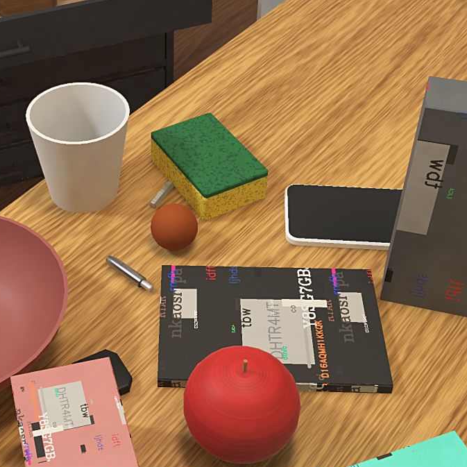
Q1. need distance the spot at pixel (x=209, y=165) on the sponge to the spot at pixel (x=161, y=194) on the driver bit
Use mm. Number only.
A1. 51

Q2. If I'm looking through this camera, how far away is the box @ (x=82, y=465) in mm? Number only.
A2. 544

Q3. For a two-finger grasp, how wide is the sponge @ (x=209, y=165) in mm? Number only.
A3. 73

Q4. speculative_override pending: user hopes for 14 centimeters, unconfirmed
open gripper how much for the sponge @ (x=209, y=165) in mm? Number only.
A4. 73

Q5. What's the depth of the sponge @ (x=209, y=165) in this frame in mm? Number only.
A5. 810

